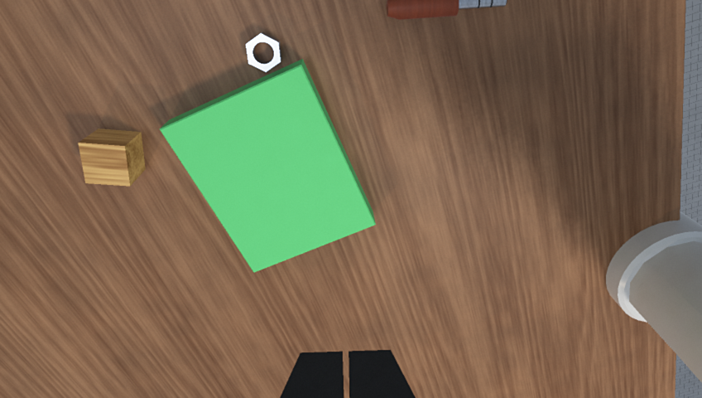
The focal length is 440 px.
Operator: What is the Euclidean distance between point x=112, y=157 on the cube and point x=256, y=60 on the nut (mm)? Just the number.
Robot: 107
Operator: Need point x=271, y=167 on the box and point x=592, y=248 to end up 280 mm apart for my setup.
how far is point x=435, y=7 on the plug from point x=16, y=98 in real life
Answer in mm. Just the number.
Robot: 265
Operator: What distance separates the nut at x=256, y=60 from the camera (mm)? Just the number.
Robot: 267
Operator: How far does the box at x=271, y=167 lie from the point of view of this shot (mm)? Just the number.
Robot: 287
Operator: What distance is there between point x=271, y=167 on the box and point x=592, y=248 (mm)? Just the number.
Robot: 263
